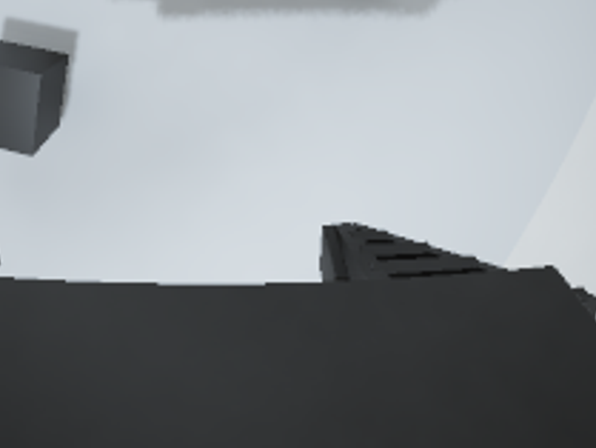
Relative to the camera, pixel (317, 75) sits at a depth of 8.8 in.
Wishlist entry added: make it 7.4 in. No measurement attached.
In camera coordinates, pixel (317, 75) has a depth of 8.8 in.
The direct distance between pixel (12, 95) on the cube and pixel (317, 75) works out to 5.4 in.
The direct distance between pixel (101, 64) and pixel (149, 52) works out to 1 in.
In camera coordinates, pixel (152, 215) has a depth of 9.9 in.
